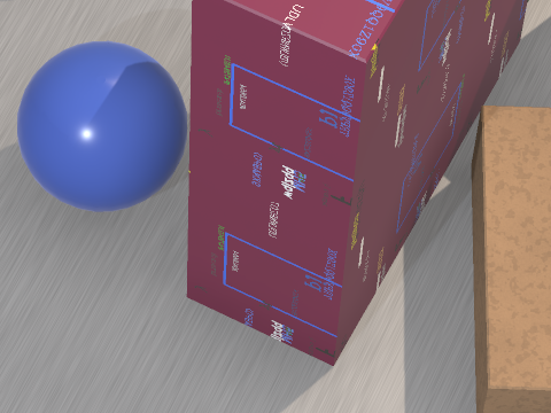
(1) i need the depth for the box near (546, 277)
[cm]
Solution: 111.6
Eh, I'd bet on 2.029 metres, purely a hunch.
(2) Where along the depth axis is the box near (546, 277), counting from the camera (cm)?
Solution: 111.6
